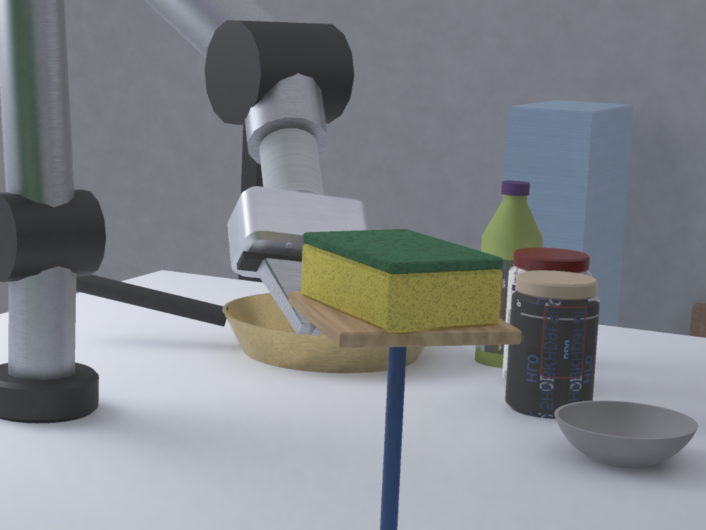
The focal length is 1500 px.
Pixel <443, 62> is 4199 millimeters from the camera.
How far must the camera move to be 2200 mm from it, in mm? 1999
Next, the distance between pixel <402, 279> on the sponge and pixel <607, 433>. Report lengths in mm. 626
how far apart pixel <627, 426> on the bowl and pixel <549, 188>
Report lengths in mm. 2167
